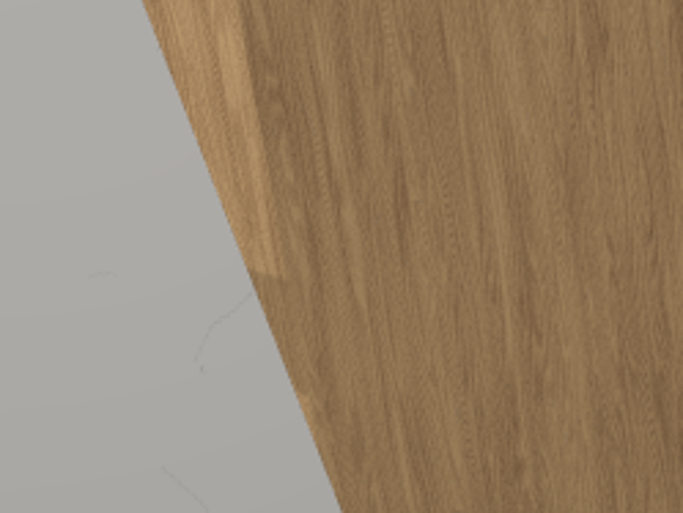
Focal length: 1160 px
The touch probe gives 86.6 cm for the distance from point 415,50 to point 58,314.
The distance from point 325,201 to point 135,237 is 87.6 cm.
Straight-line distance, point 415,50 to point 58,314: 86.6 cm.
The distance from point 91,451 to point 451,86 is 87.2 cm.
